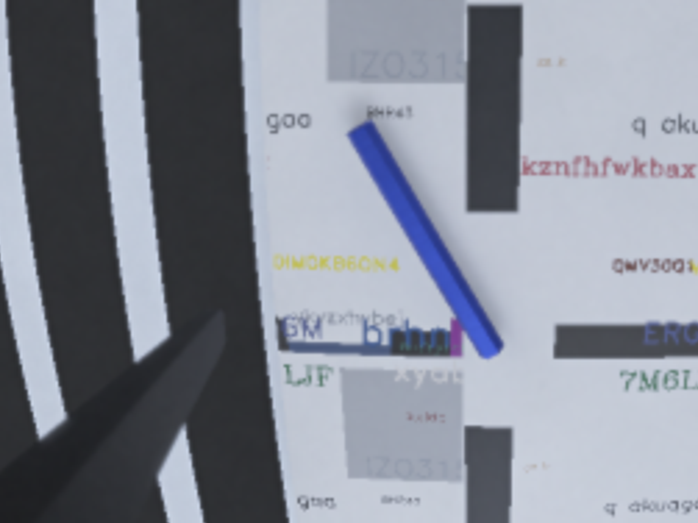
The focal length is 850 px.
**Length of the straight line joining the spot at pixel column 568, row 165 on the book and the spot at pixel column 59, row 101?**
13.4 cm.

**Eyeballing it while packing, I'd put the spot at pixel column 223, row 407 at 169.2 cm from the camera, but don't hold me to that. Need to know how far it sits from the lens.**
24.2 cm.

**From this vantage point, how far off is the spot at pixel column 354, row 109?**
18.4 cm.

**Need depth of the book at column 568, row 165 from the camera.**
18 cm.

